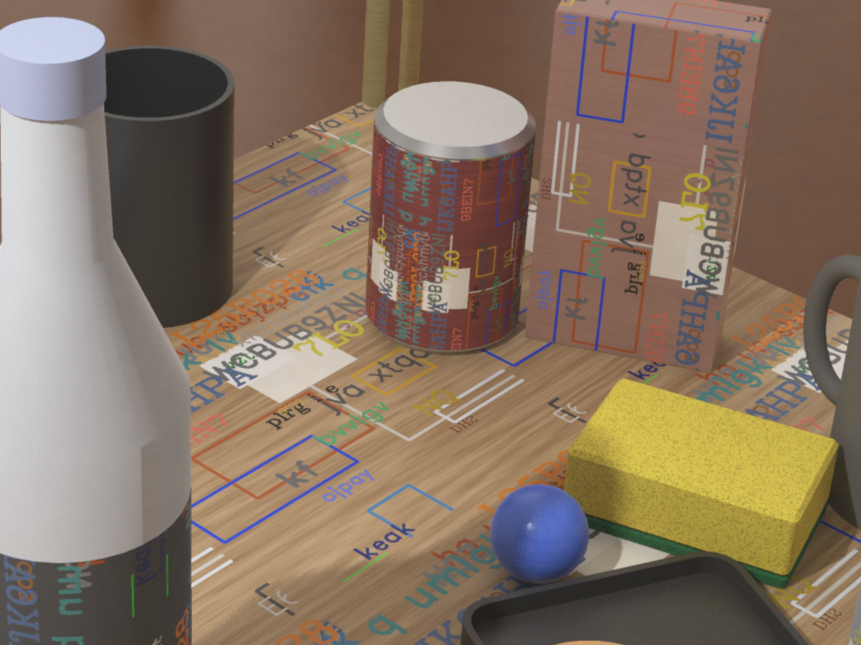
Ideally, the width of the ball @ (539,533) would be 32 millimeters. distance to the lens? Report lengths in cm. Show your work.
True span ≈ 3.9 cm
Edges: (504, 498), (574, 569)
Span in the image = √((574 − 504)² + (569 − 498)²) = 100 px
Focal length ≈ 2160 px
Depth = focal length × true span / span in the image = 2160 × 3.9 / 100 = 84.2 cm
